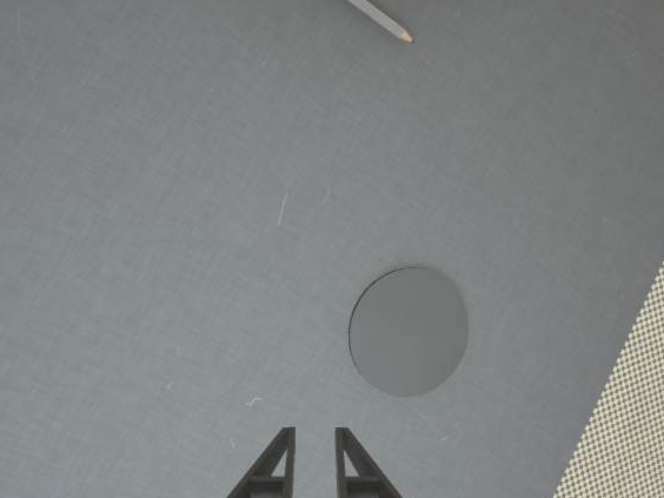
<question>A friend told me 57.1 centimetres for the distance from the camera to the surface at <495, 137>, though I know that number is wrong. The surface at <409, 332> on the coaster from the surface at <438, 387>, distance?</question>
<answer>5.3 centimetres.</answer>
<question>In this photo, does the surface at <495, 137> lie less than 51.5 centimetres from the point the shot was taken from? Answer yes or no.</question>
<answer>Yes.</answer>
